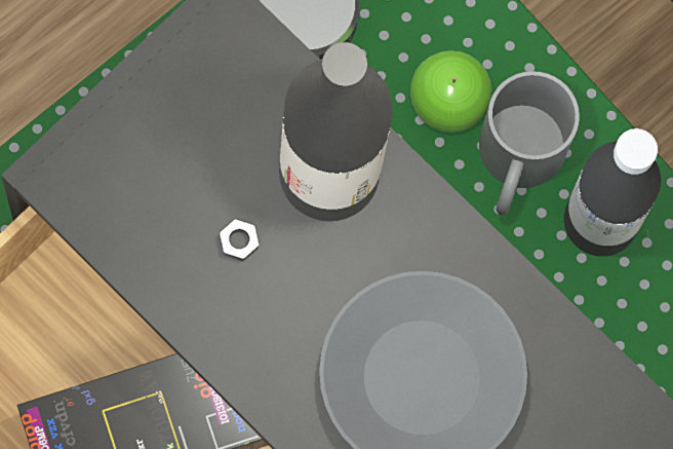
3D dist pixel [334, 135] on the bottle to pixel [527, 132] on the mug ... 42 centimeters.
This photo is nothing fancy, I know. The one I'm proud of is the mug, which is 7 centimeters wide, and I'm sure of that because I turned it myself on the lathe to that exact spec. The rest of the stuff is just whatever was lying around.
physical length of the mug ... 11 centimeters.
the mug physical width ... 7 centimeters.
